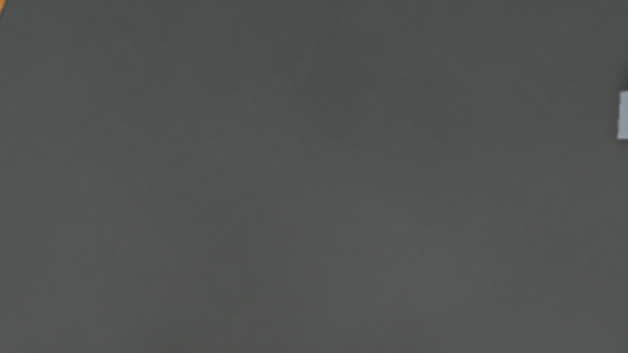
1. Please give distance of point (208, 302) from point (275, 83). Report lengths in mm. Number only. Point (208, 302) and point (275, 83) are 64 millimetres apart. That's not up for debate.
64
